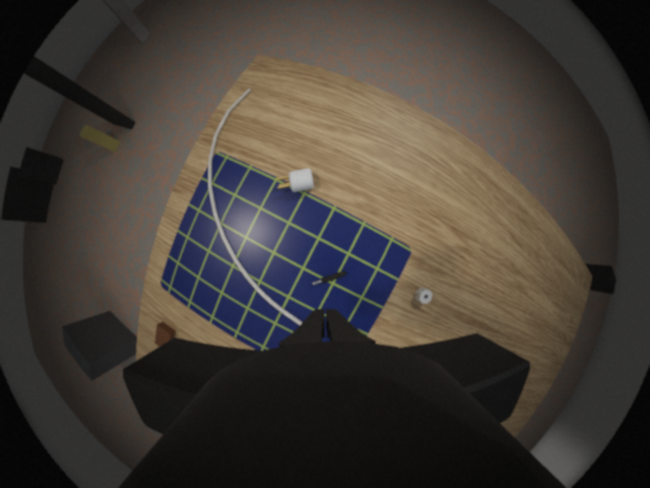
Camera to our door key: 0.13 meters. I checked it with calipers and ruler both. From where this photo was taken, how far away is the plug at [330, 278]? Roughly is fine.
About 0.31 meters.
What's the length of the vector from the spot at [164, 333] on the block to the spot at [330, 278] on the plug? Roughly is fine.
About 0.32 meters.
